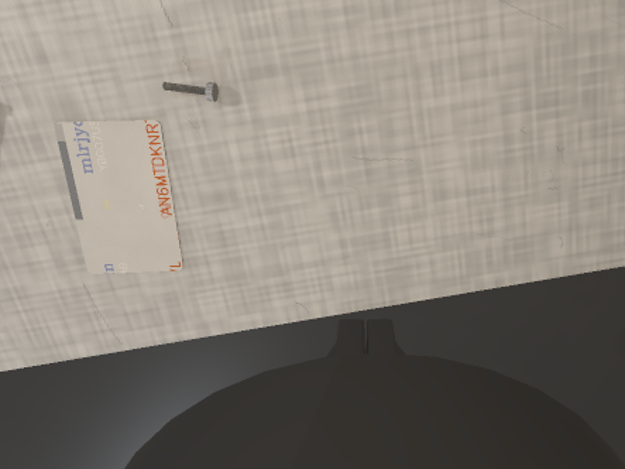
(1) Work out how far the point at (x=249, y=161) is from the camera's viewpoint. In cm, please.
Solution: 20.2 centimetres.
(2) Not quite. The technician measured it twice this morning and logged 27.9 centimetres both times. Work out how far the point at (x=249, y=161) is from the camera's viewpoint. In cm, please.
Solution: 27.9 centimetres.
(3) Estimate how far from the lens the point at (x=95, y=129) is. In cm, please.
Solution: 28.1 centimetres.
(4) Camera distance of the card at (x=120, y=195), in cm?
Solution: 29.7 centimetres.
